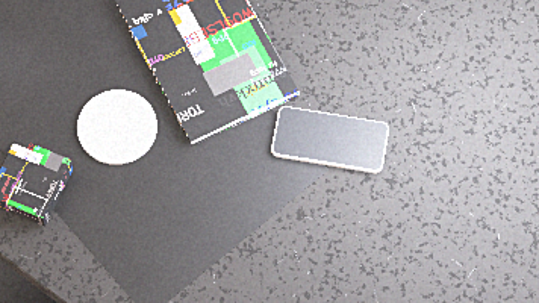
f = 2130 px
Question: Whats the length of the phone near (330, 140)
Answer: 0.14m

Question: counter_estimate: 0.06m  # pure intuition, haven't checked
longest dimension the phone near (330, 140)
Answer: 0.14m

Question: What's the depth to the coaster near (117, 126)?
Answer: 2.68m

